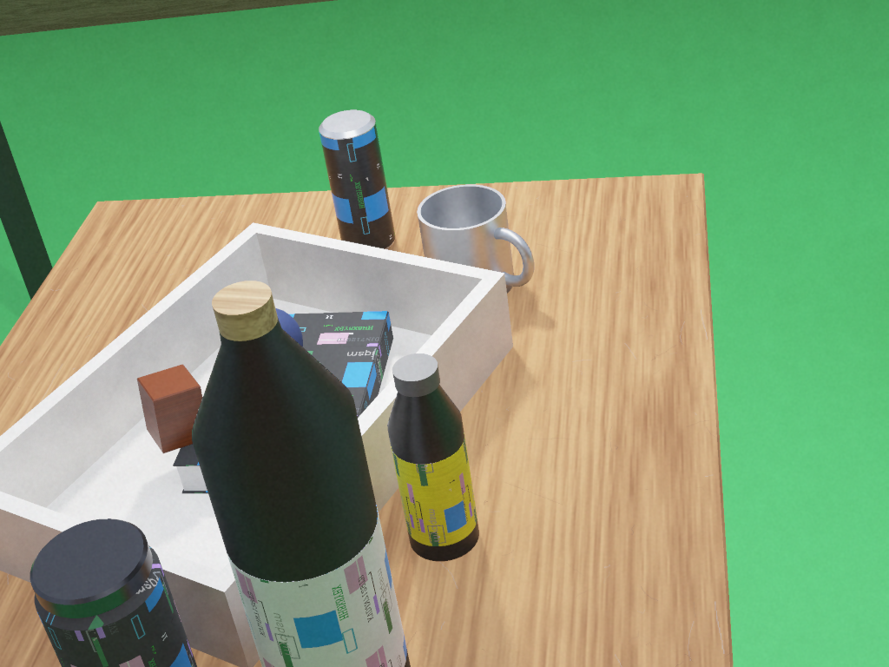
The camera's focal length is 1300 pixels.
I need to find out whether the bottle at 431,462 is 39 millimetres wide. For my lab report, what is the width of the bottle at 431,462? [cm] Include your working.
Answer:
Distance ≈ 87.6 cm
Edges: (394, 463), (466, 451)
Apparent size = √((466 − 394)² + (463 − 451)²) = 73 px
True size = distance × apparent size / focal length = 87.6 × 73 / 1300 = 4.9 cm
